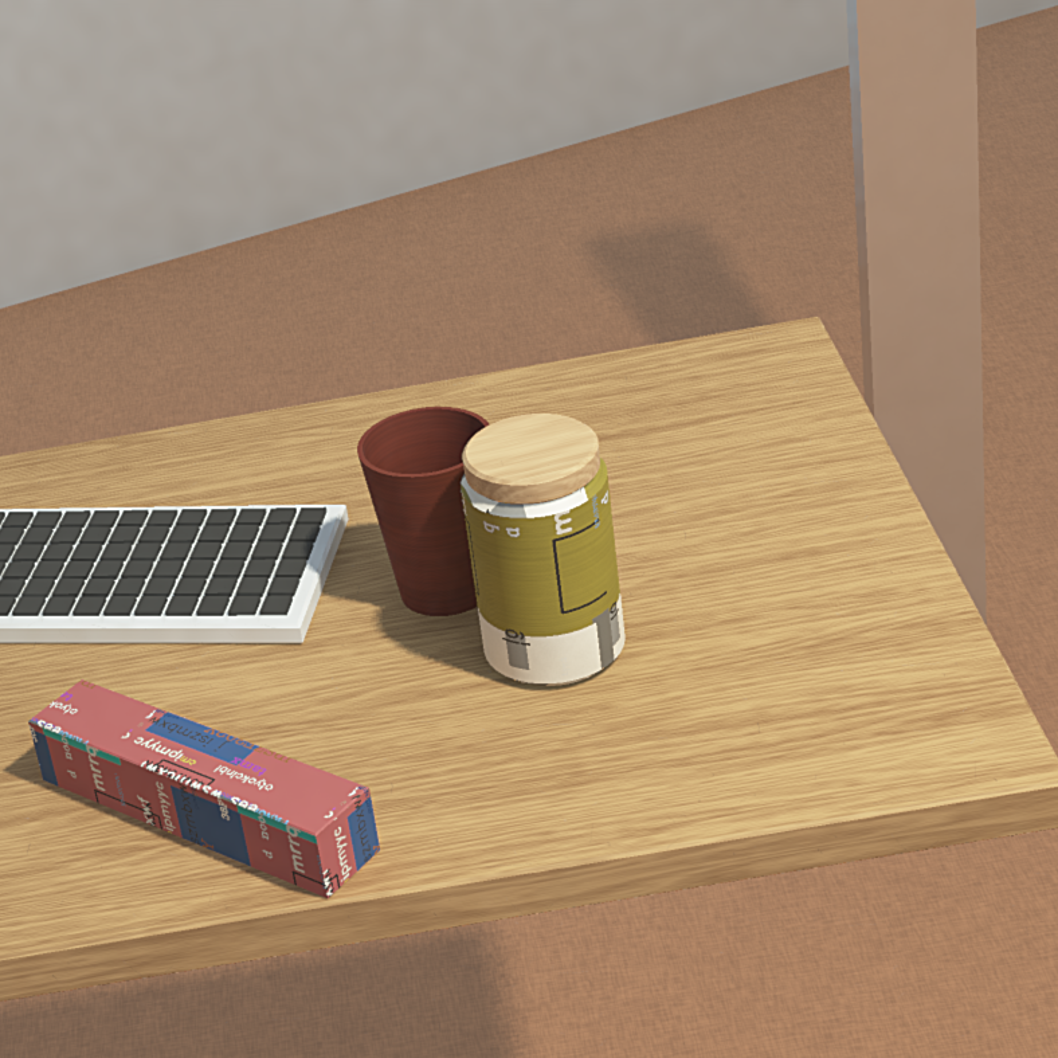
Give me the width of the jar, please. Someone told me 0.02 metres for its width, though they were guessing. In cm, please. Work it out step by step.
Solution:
Depth ≈ 137.0 cm
Edges: (472, 559), (614, 539)
Size in the image = √((614 - 472)² + (559 - 539)²) = 143 px
Focal length ≈ 2580 px
True size = depth × size in the image / focal length = 137.0 × 143 / 2580 = 7.6 cm
